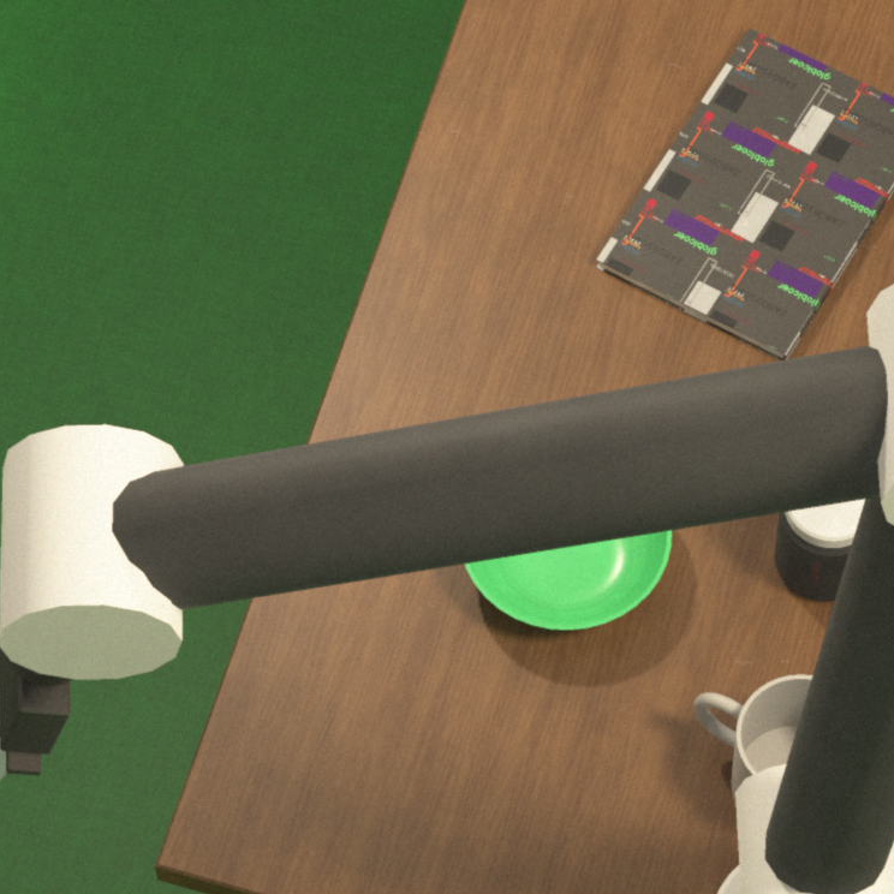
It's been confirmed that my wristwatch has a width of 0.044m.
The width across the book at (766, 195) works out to 0.16m.
